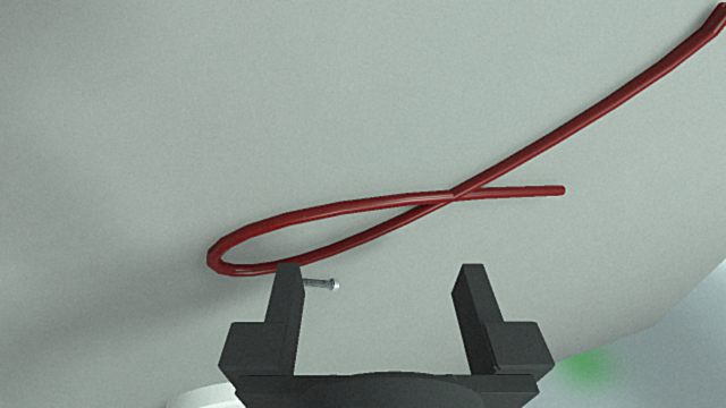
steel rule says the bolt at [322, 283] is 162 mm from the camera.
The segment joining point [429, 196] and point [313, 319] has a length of 129 mm.
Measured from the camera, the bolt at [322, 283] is 162 mm away.
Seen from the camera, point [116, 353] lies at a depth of 170 mm.
